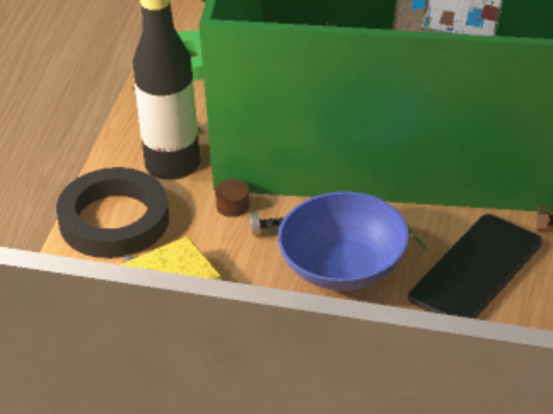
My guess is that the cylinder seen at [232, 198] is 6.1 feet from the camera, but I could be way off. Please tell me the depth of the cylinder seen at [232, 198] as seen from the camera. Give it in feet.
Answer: I'd estimate 7.2 feet.
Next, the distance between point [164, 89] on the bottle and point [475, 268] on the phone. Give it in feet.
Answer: They're about 1.2 feet apart.
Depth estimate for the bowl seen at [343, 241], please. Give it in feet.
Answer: That's 7.1 feet.
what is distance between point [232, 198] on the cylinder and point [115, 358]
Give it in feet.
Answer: approx 1.1 feet
